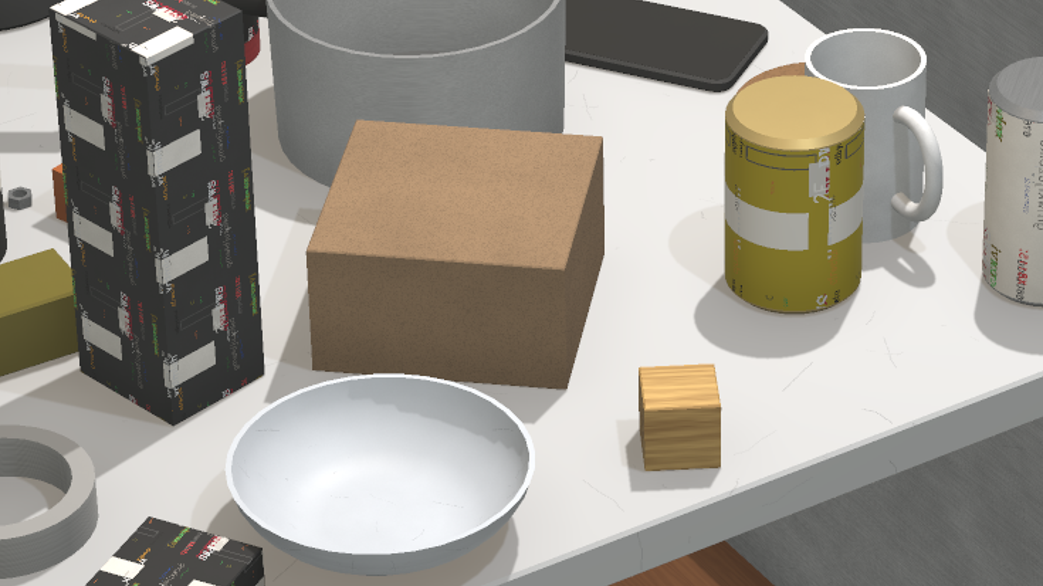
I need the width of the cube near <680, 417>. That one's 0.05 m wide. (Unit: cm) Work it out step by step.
Actual size ≈ 5.0 cm (from the question)
No estimate is needed, so the answer is 5.0 cm.
